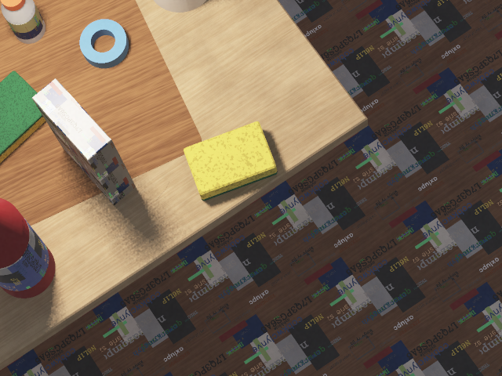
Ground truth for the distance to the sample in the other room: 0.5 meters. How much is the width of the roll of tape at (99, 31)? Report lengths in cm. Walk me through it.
Depth ~ 203.3 cm
Endpoints: (83, 53), (125, 33)
Apparent span = sqrt((125 - 83)**2 + (53 - 33)**2) = 47 px
Focal length ~ 1580 px
True span = depth * apparent span / focal length = 203.3 * 47 / 1580 = 6.0 cm
